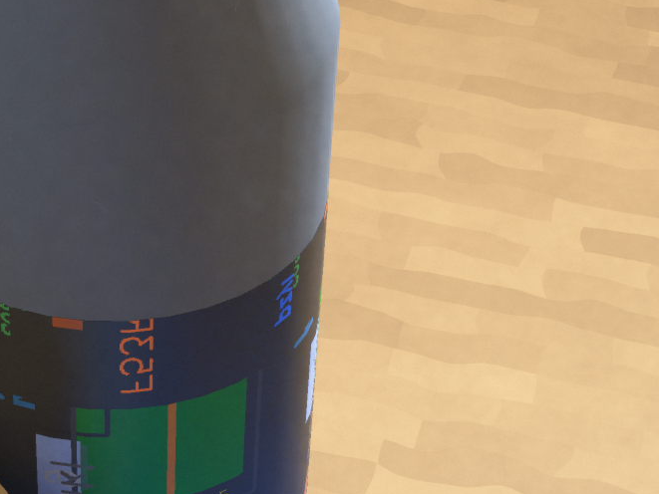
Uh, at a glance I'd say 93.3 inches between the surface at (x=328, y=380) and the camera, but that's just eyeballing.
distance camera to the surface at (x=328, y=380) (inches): 67.3
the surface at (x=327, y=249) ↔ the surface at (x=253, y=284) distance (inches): 58.9
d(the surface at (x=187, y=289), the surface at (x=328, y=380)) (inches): 54.2
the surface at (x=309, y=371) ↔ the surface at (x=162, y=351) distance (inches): 1.8
